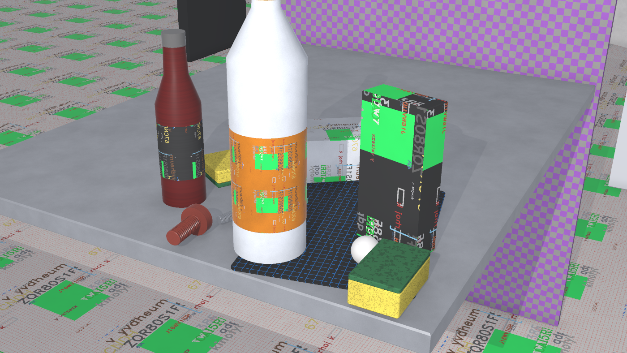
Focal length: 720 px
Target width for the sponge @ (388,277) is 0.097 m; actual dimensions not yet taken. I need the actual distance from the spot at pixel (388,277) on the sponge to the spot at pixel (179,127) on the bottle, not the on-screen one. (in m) 0.35
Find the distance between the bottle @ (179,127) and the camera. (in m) 0.917
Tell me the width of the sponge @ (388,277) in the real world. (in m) 0.077
